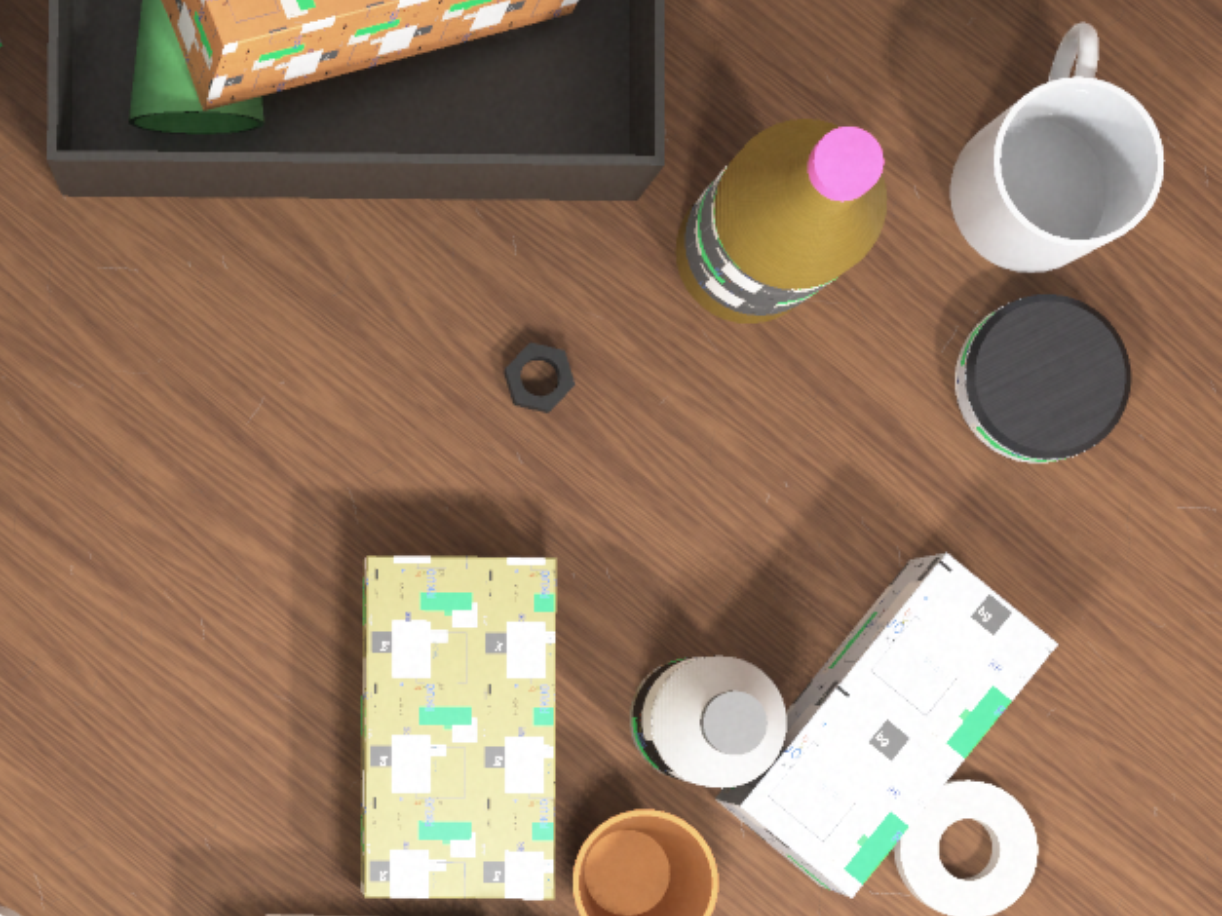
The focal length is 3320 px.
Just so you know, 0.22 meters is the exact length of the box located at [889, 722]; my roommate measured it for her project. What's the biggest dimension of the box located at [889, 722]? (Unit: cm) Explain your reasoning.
Real span = 22.0 cm (given)
No estimate is needed, so the answer is 22.0 cm.
